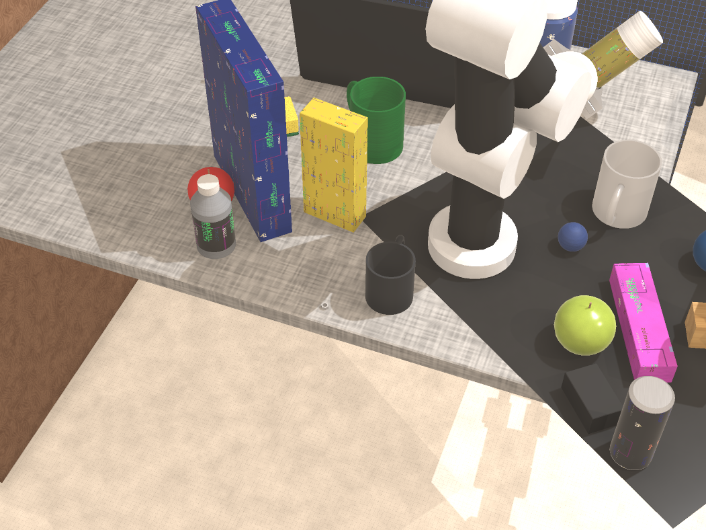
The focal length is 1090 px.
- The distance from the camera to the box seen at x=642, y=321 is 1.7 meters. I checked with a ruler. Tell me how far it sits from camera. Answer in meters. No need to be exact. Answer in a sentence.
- Measured from the camera, the box seen at x=642, y=321 is 1.7 meters away.
